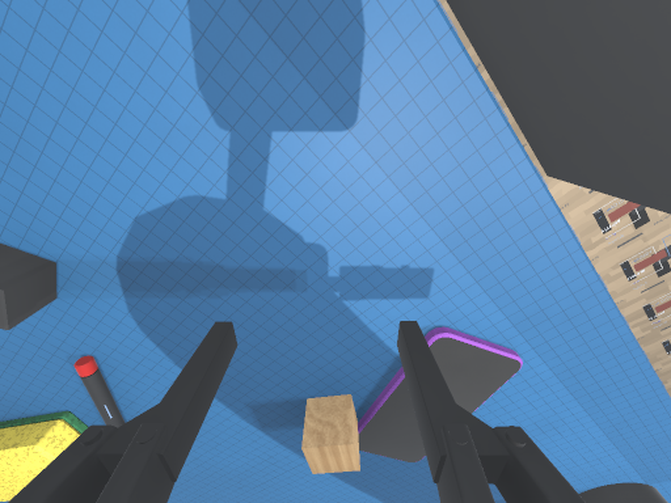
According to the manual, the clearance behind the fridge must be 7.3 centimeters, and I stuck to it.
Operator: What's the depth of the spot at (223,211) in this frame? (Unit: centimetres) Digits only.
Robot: 13.6
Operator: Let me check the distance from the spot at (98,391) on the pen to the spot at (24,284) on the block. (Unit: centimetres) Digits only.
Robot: 10.1
